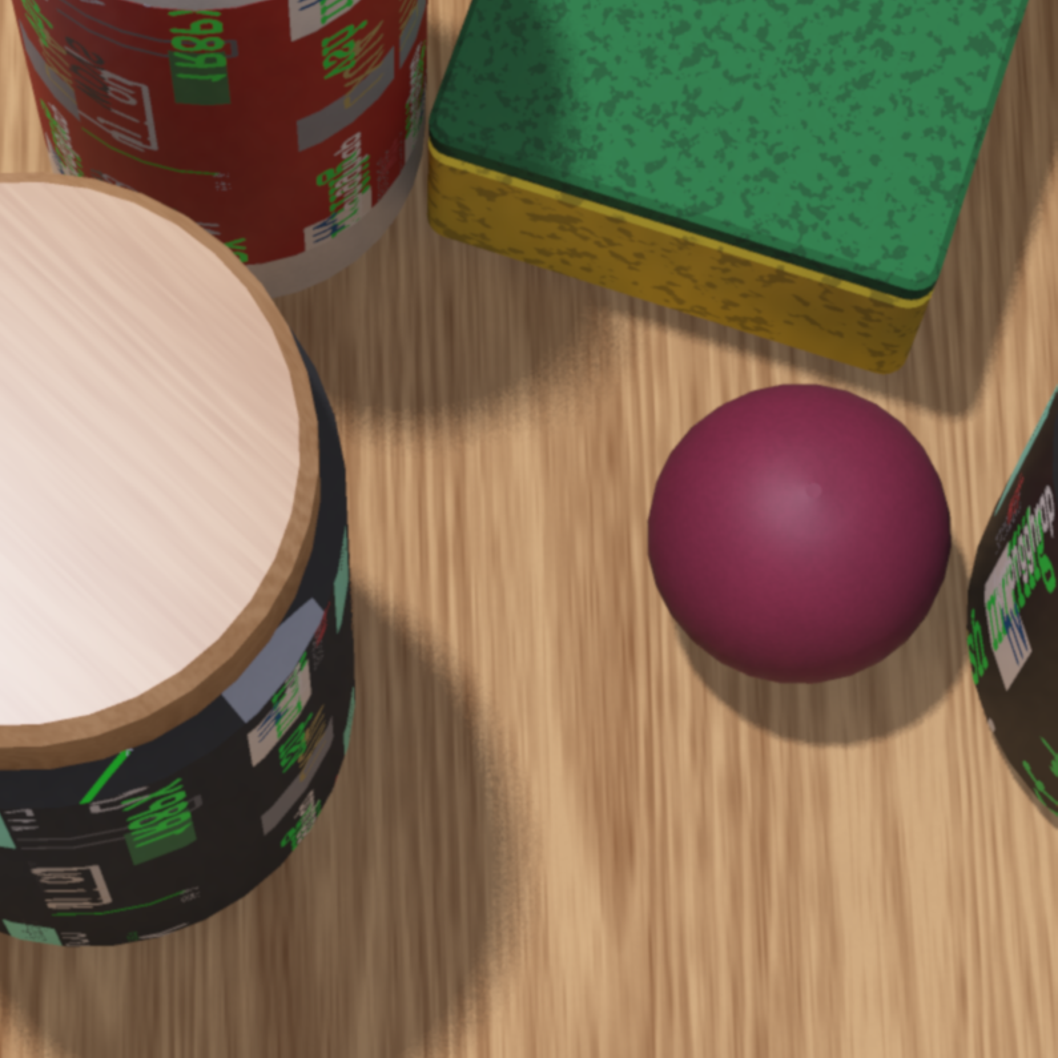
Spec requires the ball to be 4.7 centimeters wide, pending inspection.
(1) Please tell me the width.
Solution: roughly 3.9 centimeters
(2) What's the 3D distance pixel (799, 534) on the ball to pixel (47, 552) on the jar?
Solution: roughly 11.8 centimeters
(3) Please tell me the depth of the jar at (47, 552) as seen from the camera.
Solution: roughly 42.1 centimeters
